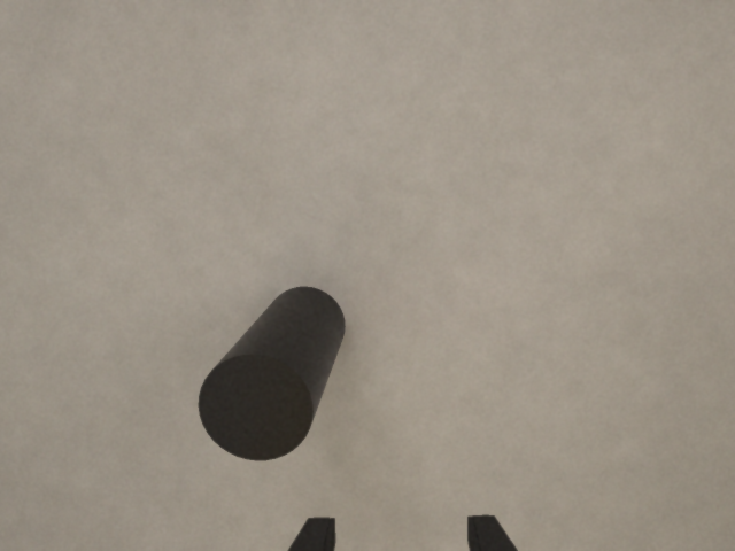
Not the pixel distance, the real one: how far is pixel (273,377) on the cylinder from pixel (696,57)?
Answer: 17.4 cm
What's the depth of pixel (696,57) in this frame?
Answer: 19 cm
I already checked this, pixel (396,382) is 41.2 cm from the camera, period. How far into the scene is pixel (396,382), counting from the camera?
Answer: 41.2 cm
